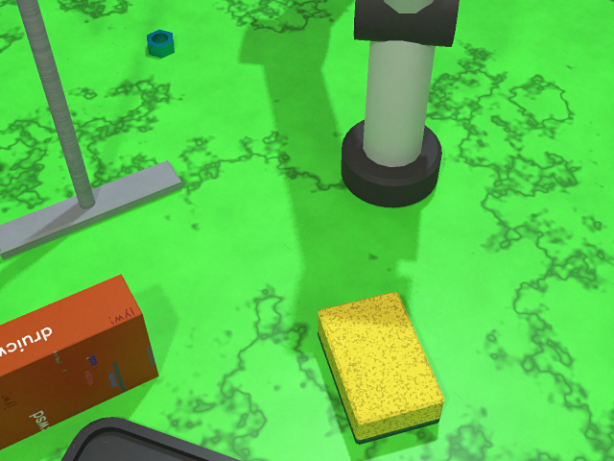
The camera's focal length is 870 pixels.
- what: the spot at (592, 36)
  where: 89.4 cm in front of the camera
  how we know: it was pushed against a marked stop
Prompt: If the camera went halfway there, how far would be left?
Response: 44.7 cm

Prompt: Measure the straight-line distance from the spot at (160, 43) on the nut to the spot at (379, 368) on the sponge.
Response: 43 cm

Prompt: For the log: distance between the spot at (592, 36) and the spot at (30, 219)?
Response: 58.1 cm

